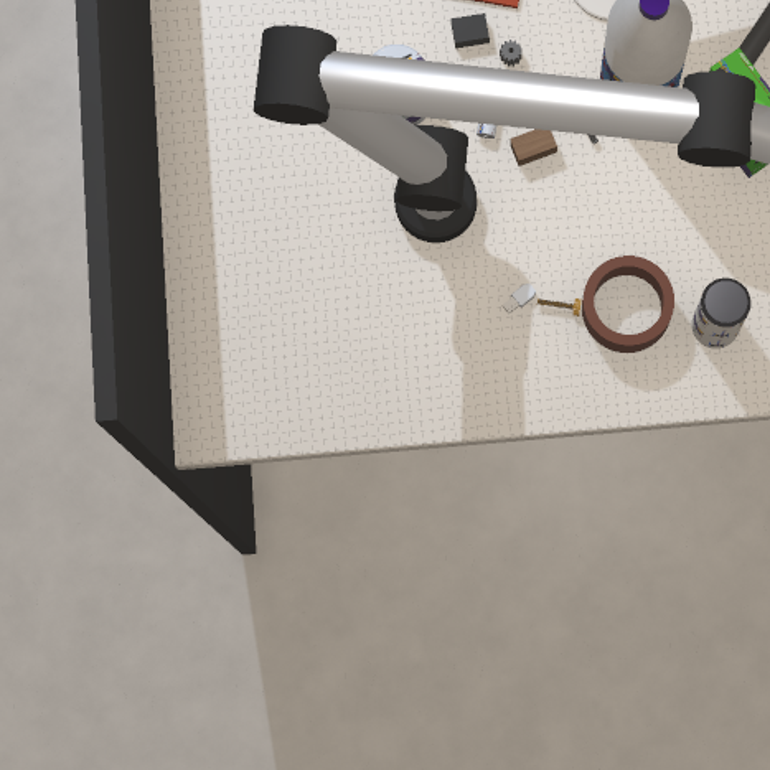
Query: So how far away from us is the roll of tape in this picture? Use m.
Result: 2.6 m
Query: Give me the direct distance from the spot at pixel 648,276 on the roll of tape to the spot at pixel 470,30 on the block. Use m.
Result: 0.3 m
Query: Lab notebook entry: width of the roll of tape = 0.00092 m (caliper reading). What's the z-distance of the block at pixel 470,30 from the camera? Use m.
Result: 2.7 m
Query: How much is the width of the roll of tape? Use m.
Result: It looks closer to 0.1 m, so I'd double-check that 0.00092 m.
